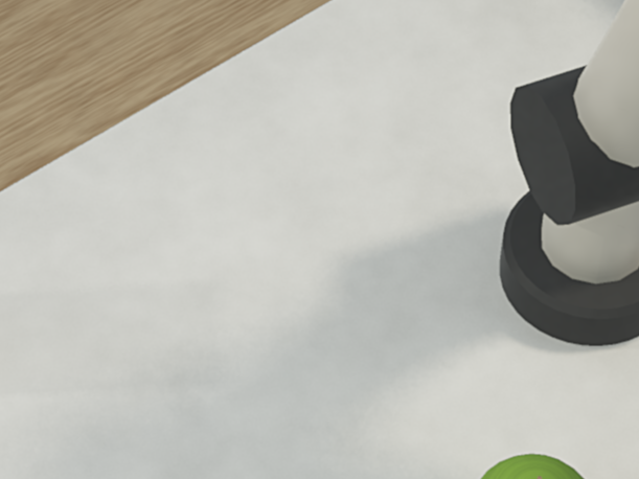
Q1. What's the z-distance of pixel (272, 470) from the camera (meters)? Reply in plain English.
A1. Seen from the camera, pixel (272, 470) lies at a depth of 1.29 metres.

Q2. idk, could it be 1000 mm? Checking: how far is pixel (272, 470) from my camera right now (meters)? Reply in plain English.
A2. The depth of pixel (272, 470) is 1.29 metres.

